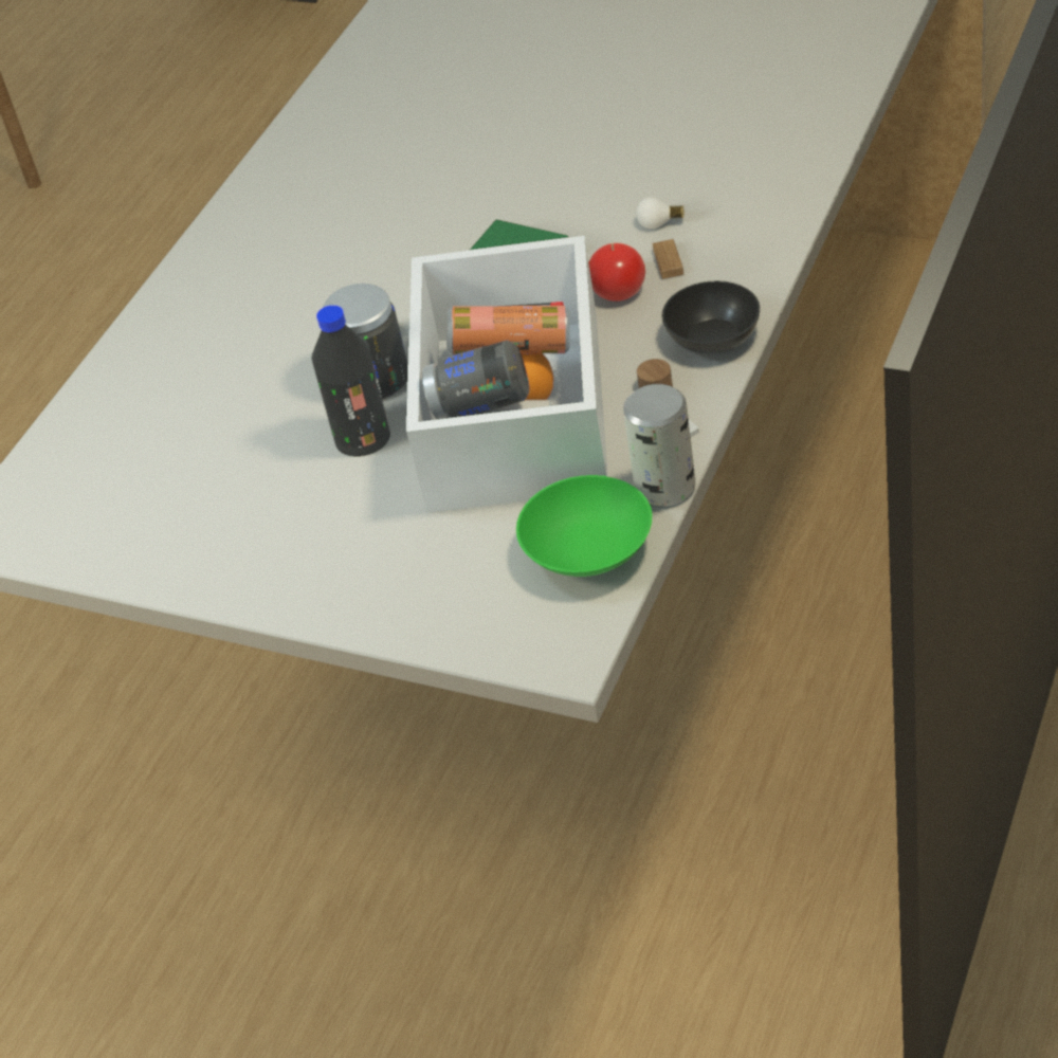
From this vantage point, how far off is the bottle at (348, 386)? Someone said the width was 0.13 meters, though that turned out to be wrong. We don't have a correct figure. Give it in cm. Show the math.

Actual size ≈ 6.3 cm
Edge pixels: (319, 387), (374, 373)
Size in pixels = √((374 − 319)² + (387 − 373)²) = 57 px
Focal length ≈ 2090 px
Distance from the camera = focal length × actual size / size in pixels = 2090 × 6.3 / 57 = 231.0 cm
